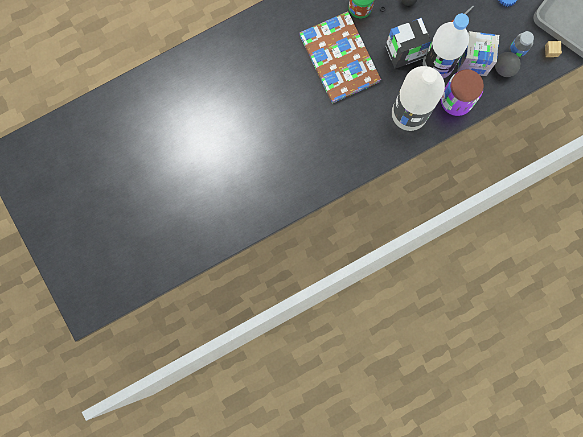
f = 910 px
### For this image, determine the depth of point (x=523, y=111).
roughly 2.92 metres

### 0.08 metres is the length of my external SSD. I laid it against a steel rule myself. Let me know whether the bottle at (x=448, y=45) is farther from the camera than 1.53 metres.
yes

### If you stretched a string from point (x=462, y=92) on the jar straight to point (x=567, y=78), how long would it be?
roughly 1.03 metres

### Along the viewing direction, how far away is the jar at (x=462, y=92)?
roughly 2.05 metres

